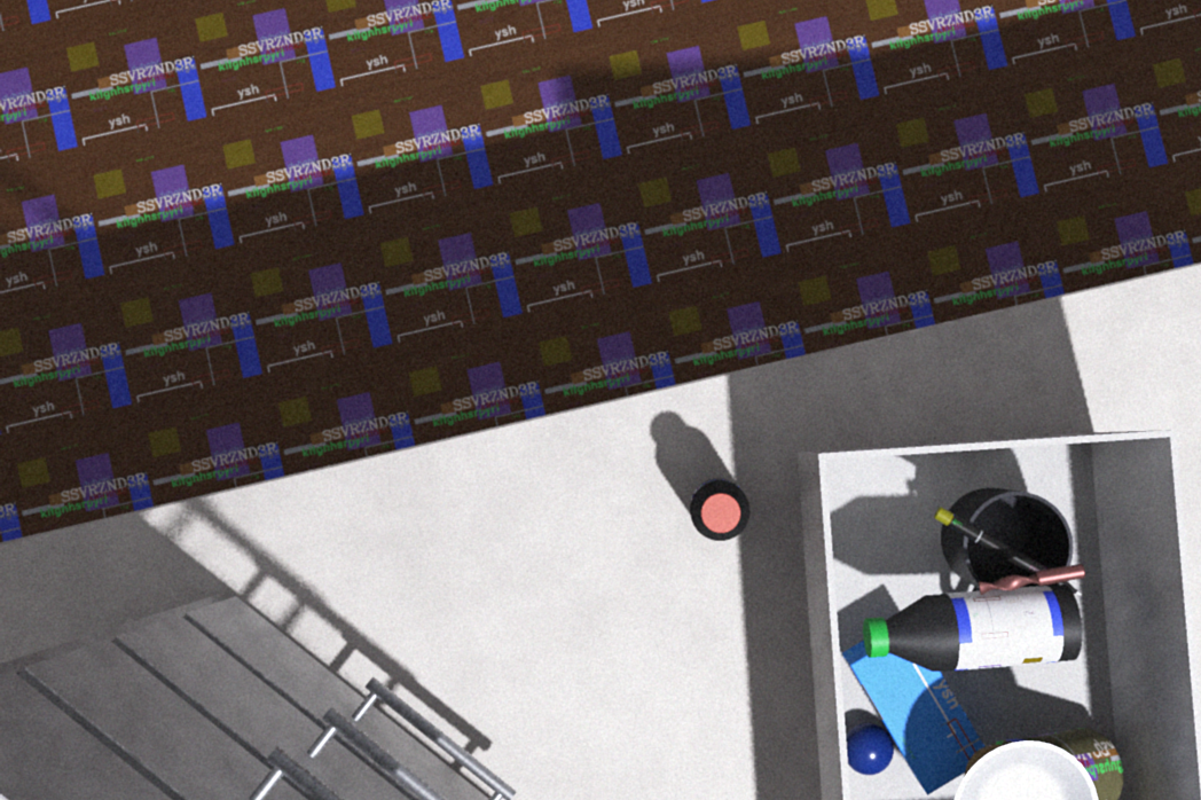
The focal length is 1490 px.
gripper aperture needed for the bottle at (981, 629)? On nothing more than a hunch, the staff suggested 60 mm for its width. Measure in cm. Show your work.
Depth: about 112.8 cm
Endpoints: (969, 591), (975, 667)
Size in pixels = sqrt((975 - 969)^2 + (667 - 591)^2) = 76 px
True size = depth * size in pixels / focal length = 112.8 * 76 / 1490 = 5.8 cm
